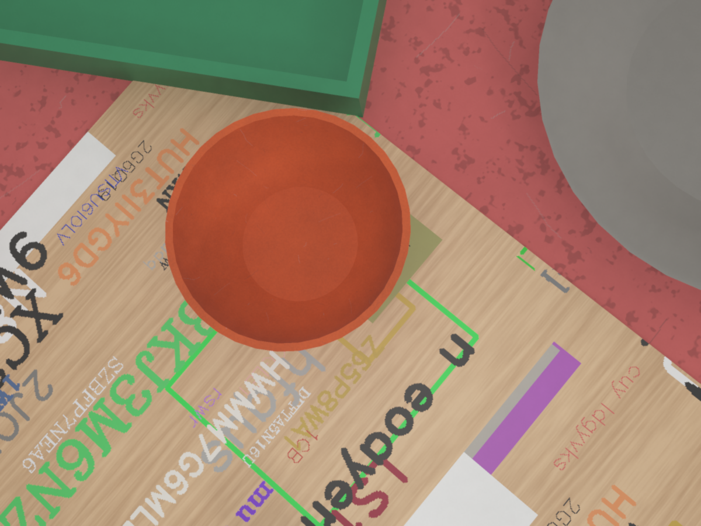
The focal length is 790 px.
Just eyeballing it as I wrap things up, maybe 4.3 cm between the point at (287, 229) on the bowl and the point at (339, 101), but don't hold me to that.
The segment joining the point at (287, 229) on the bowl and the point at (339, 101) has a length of 5.7 cm.
